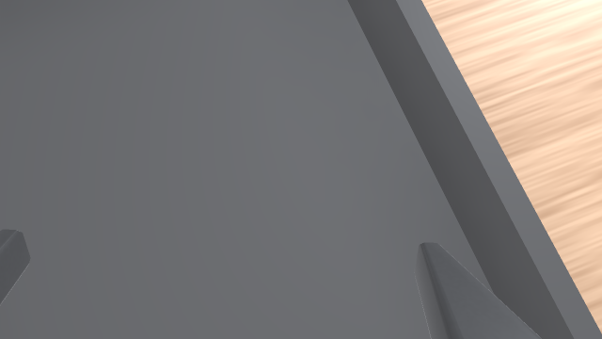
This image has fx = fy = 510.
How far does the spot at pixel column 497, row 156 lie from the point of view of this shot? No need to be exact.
~13 centimetres

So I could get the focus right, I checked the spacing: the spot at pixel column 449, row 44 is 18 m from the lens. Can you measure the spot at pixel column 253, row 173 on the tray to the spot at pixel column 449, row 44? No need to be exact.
~8 centimetres

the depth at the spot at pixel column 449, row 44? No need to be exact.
Roughly 18 centimetres. The 18 m figure must have the wrong number or unit.

